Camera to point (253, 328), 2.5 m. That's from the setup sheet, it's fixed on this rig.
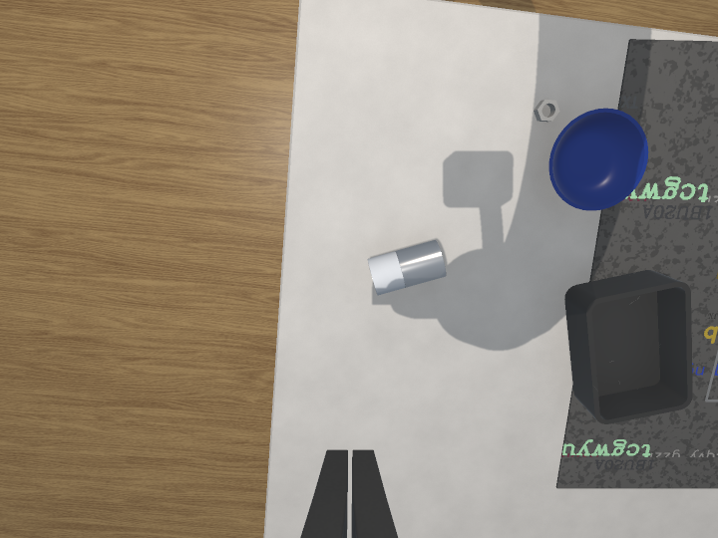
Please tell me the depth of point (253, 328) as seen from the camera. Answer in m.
2.5 m

